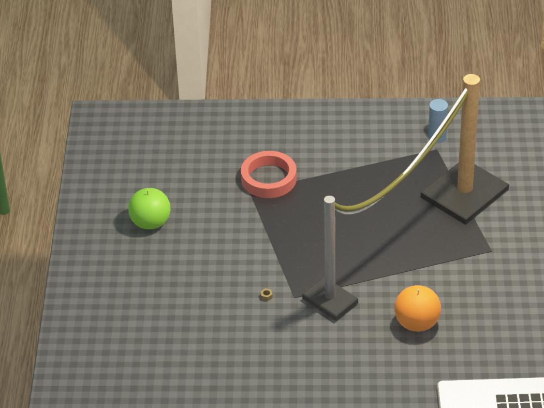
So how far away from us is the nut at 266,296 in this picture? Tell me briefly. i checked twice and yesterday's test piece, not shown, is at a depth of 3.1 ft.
Estimated at 11 ft.
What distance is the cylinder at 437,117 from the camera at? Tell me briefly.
The depth is 11.8 ft.
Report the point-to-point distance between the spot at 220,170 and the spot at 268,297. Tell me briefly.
Roughly 1.1 ft in a straight line.
